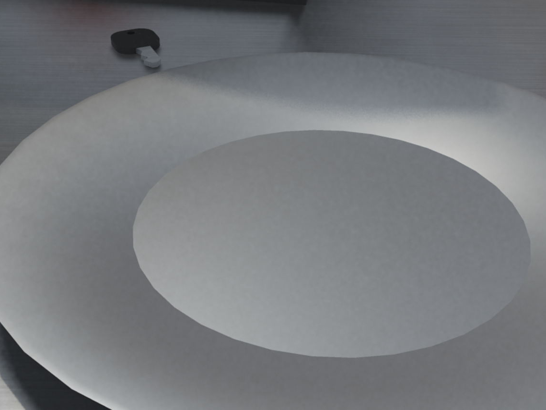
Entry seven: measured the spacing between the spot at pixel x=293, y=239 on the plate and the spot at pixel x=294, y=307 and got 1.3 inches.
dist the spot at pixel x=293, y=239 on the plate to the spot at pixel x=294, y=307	1.3 inches
